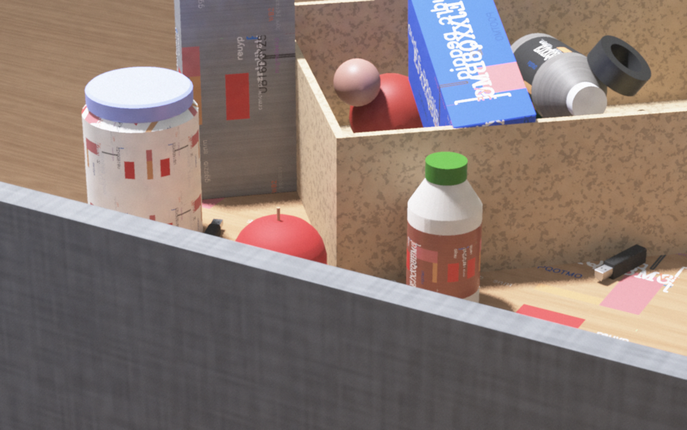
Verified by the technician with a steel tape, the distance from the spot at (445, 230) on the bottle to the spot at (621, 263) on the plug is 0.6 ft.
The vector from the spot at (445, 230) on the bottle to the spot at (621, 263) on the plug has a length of 0.6 ft.
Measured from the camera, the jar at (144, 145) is 4.8 ft away.
